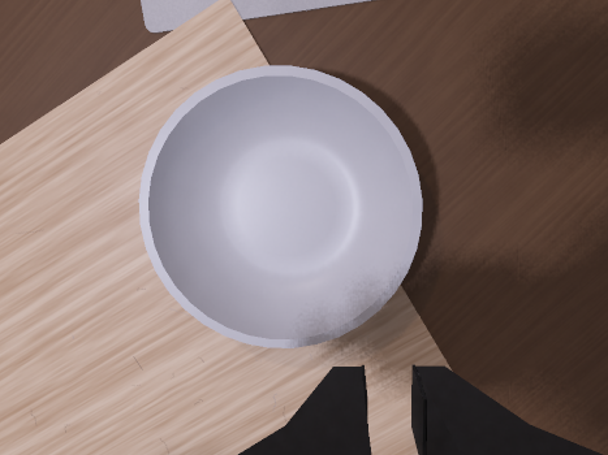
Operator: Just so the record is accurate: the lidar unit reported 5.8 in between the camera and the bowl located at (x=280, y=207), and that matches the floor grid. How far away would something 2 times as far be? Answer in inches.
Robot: 11.6 in
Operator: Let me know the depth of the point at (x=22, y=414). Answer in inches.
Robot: roughly 6.6 in
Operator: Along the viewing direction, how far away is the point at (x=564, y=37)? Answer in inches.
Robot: roughly 5.4 in
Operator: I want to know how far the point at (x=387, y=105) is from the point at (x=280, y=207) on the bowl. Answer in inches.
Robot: roughly 1.8 in
